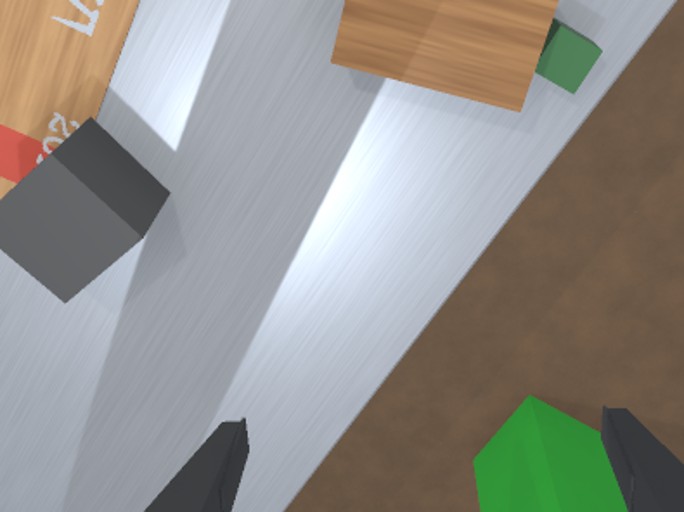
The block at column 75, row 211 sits 38 centimetres from the camera.
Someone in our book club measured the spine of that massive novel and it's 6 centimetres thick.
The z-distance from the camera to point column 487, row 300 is 117 centimetres.
